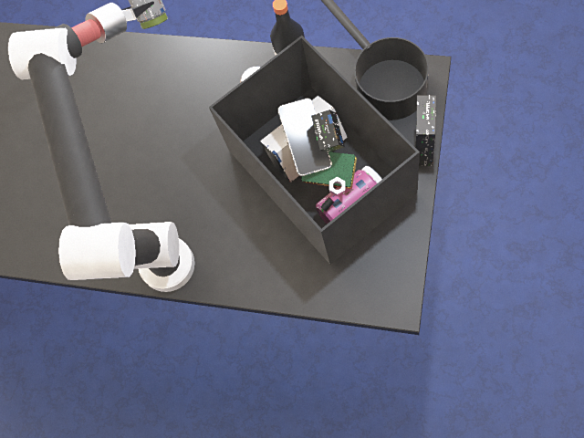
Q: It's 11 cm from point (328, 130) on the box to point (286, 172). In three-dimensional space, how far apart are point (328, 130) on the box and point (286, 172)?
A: 11 cm
